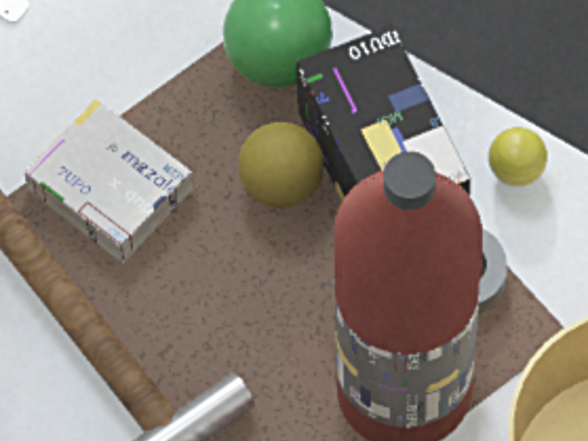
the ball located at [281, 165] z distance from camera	2.4 metres
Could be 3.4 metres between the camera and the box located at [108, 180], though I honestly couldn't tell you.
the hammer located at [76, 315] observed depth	2.3 metres
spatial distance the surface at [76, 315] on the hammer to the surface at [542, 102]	1.1 metres
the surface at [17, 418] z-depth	2.3 metres
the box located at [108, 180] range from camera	2.4 metres
